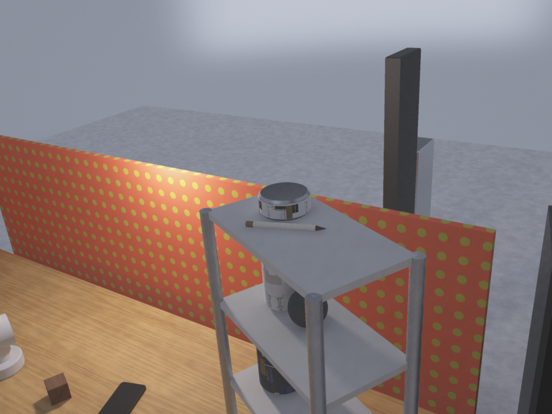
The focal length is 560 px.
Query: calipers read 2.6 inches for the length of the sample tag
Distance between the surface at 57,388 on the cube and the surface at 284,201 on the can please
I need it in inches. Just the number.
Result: 32.1
